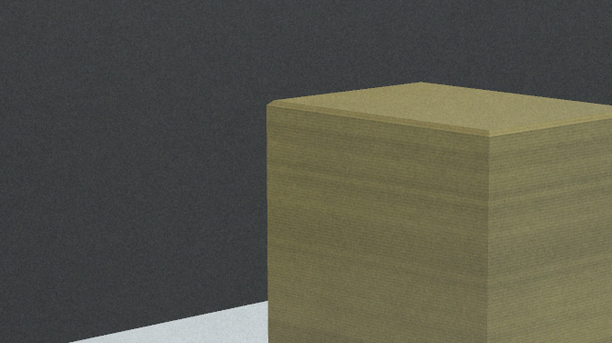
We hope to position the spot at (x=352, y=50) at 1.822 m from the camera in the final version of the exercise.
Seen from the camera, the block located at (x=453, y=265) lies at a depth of 0.337 m.
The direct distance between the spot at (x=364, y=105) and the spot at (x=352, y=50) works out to 0.345 m.
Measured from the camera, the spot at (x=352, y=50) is 0.701 m away.
